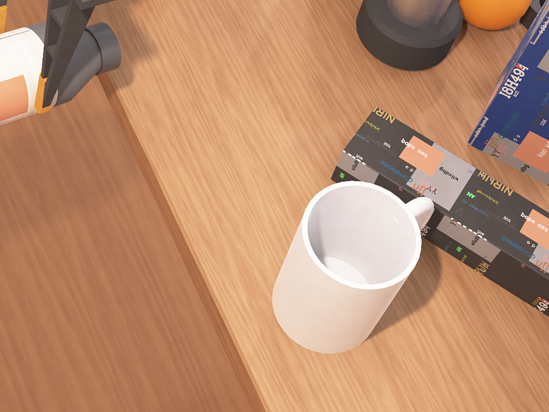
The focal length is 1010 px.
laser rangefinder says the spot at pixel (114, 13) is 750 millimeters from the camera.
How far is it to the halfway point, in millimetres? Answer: 375 millimeters
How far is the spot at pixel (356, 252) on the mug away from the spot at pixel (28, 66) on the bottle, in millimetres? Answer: Roughly 238 millimeters
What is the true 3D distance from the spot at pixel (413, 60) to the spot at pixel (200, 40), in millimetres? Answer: Roughly 159 millimeters
